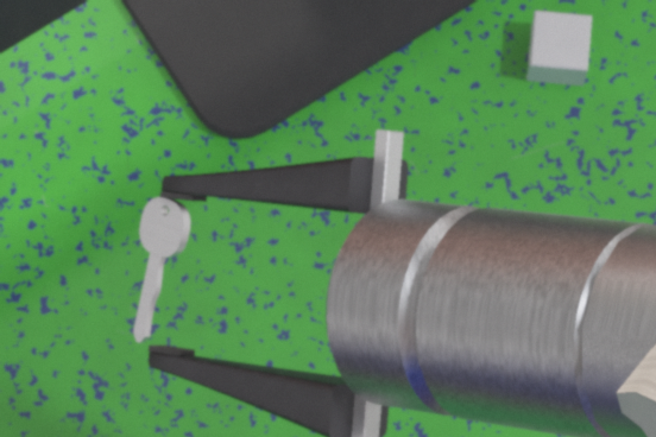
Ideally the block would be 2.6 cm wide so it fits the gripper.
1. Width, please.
2.9 cm.
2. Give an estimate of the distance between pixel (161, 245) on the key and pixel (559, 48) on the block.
42.6 cm.
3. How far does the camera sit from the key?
98.4 cm.
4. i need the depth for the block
136.1 cm.
